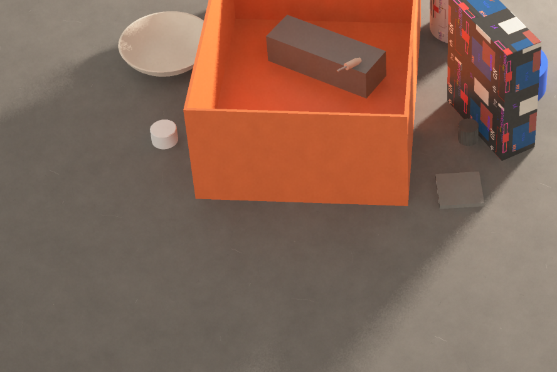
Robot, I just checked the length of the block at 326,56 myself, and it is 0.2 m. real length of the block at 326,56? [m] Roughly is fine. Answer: 0.2 m.
